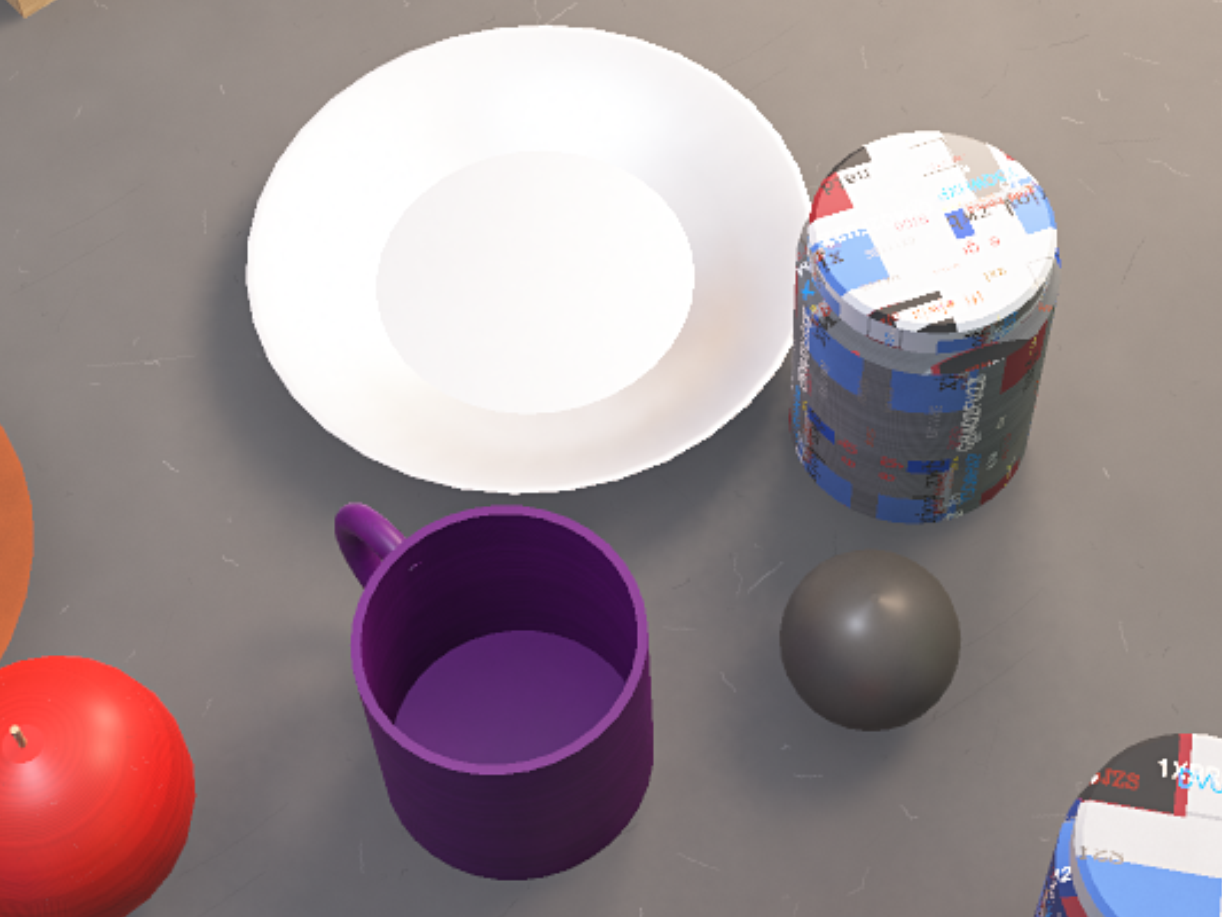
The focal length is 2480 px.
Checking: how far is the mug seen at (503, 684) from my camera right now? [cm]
80.1
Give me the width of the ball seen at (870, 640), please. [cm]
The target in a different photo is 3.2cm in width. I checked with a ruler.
5.5
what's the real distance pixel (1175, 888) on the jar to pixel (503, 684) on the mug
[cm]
25.5
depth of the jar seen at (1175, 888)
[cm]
62.1
